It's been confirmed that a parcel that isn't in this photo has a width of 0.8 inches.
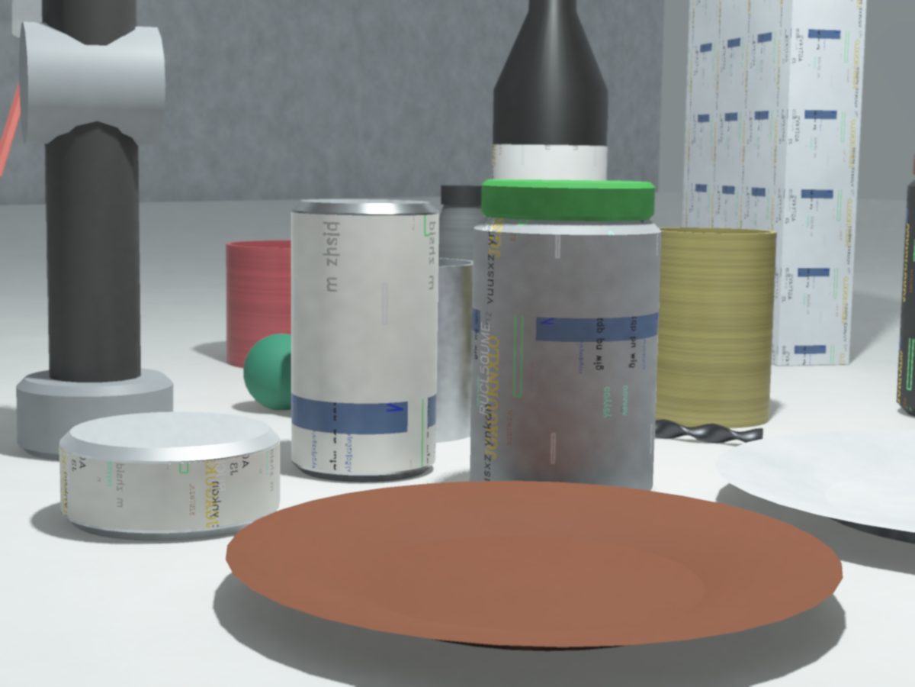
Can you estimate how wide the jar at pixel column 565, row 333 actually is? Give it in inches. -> 3
